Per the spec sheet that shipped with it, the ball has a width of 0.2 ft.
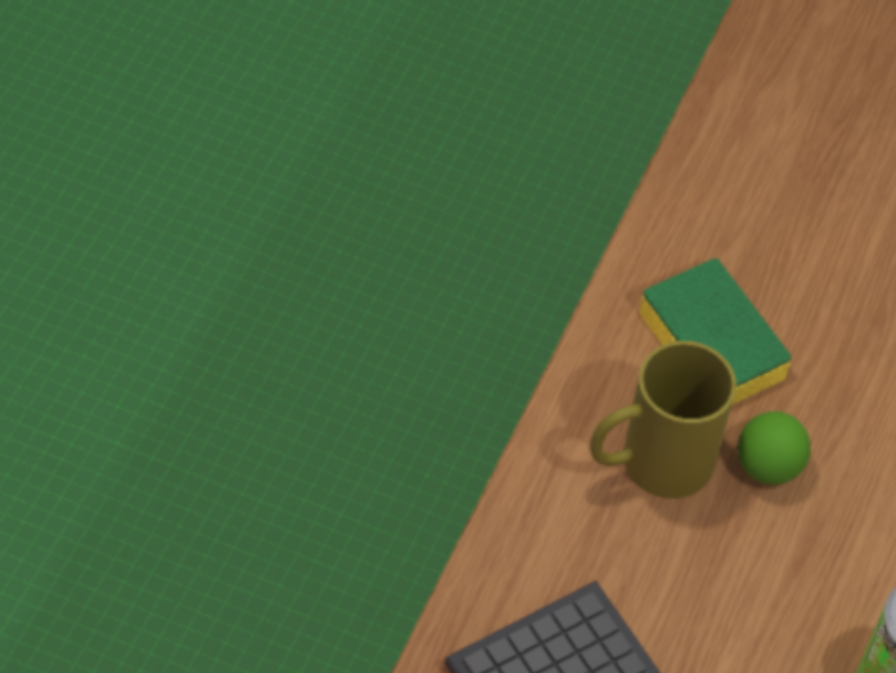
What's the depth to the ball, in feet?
6.9 ft.
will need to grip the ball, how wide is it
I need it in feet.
0.2 ft.
